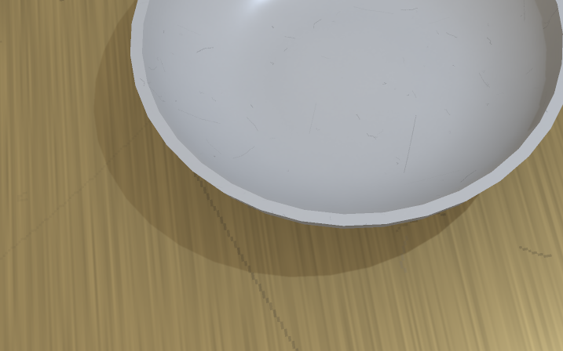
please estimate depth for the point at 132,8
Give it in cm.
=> ~30.2 centimeters
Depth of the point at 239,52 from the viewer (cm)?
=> ~28.7 centimeters
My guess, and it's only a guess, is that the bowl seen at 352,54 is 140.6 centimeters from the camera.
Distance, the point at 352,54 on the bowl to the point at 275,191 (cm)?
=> ~5.2 centimeters
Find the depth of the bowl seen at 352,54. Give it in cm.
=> ~28.6 centimeters
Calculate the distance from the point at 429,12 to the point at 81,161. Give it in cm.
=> ~10.4 centimeters
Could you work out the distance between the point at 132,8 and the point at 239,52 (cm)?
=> ~3.8 centimeters
